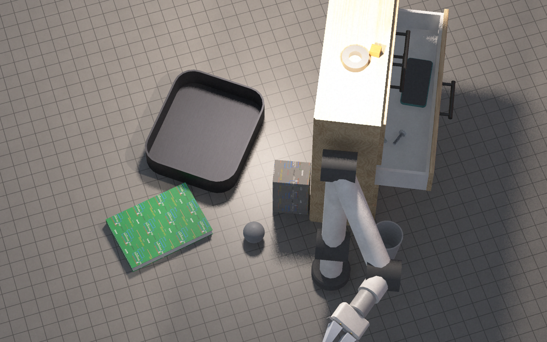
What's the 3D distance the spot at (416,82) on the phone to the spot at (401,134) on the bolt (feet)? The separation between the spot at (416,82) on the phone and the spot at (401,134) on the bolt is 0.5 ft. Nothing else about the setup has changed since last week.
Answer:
0.5 ft
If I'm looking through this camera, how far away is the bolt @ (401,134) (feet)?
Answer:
approximately 13.5 ft
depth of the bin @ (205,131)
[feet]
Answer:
approximately 14.3 ft
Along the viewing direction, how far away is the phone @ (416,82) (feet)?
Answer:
approximately 13.7 ft
